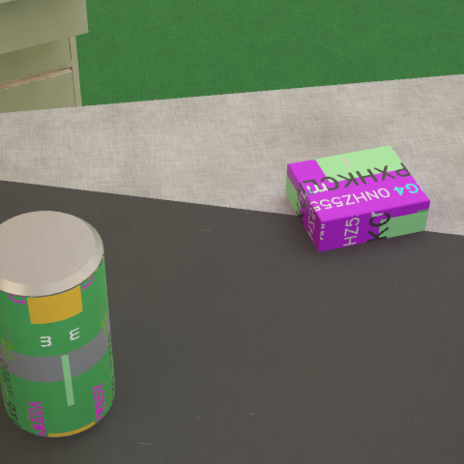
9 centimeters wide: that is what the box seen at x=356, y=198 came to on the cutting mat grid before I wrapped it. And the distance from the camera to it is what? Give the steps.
Physical span ≈ 9.0 cm (from the question)
Opposite edges: (295, 209), (417, 185)
Span in the image = √((417 - 295)² + (209 - 185)²) = 124 px
Focal length ≈ 1020 px
Distance from the camera = focal length · physical span / span in the image = 1020 · 9.0 / 124 = 74.0 cm
